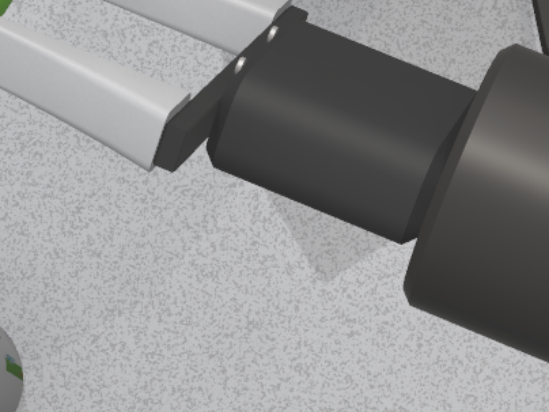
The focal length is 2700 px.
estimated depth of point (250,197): 99.3 cm
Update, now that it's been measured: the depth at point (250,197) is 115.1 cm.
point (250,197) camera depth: 115.1 cm
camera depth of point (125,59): 116.6 cm
